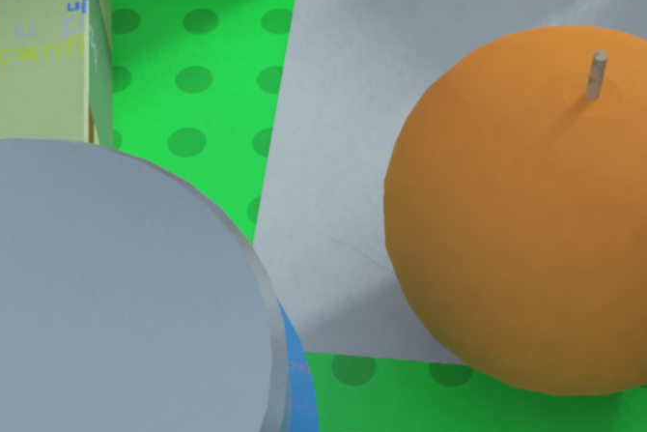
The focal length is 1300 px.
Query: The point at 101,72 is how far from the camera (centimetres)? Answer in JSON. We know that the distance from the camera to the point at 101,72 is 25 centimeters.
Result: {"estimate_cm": 25}
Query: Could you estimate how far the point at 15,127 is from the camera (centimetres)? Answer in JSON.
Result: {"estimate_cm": 22.1}
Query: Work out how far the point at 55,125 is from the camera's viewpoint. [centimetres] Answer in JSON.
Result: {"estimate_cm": 22.1}
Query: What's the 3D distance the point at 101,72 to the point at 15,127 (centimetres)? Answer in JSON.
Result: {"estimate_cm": 3.3}
